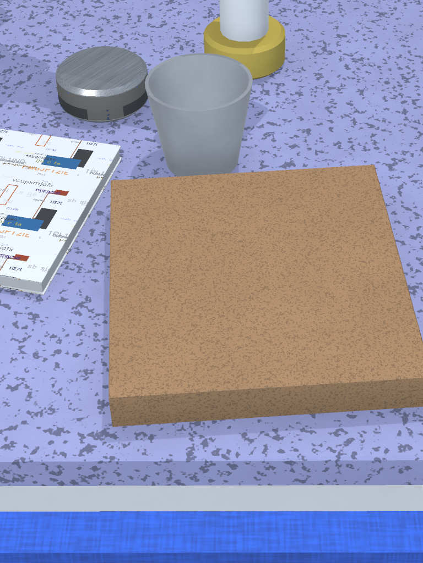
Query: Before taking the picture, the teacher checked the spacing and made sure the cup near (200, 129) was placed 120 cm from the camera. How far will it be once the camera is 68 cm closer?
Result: 52 cm
